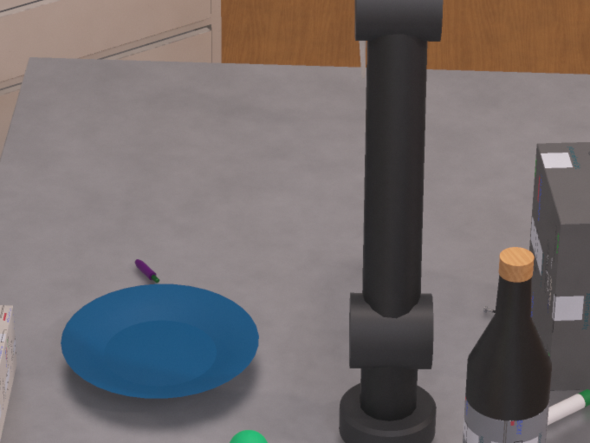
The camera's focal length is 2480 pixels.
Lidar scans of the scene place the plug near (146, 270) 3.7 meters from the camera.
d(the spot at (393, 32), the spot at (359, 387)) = 0.54 meters
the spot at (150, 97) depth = 4.16 meters
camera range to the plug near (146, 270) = 3.7 meters
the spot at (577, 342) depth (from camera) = 3.43 meters
